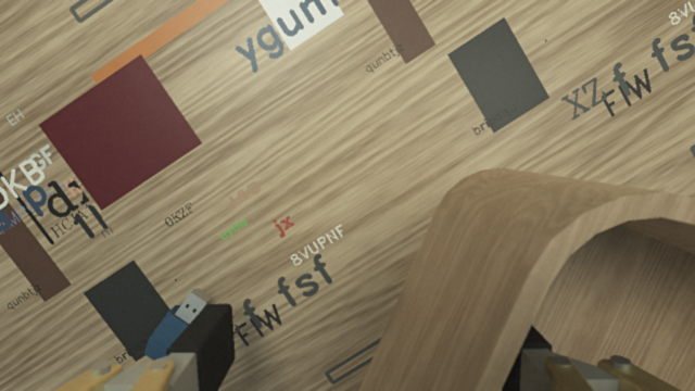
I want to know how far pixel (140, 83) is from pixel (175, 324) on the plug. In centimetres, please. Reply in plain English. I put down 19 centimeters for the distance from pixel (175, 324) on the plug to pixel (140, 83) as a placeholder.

I get 10 centimeters.

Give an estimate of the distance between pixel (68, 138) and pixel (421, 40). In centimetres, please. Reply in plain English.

Roughly 15 centimeters.

